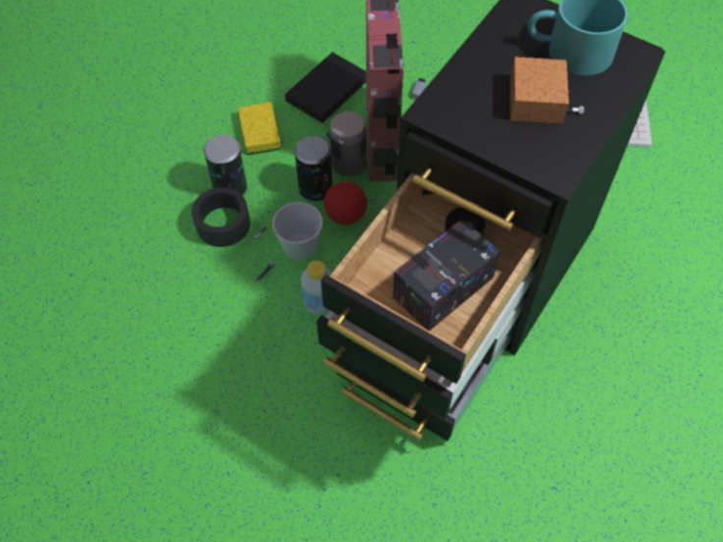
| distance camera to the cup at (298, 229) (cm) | 157 |
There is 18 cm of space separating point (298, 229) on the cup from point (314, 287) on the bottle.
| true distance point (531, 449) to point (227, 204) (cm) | 69 |
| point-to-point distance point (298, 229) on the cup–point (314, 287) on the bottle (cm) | 18 |
